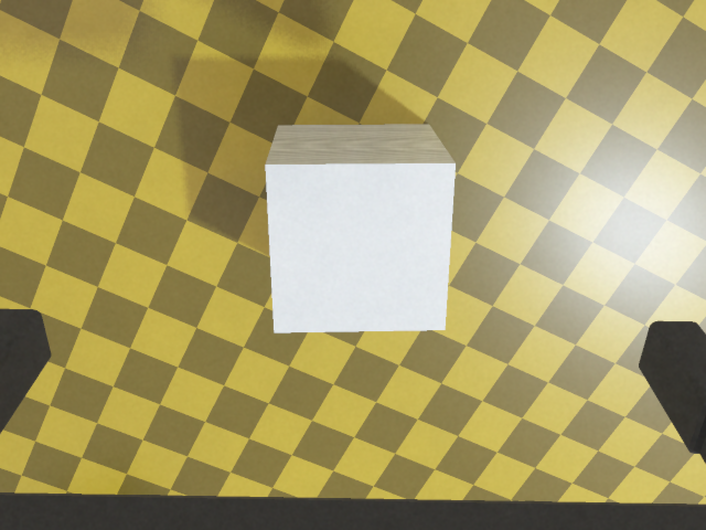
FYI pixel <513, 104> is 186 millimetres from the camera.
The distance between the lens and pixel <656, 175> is 196 millimetres.
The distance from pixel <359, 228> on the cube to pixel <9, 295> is 118 millimetres.
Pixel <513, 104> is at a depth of 186 millimetres.
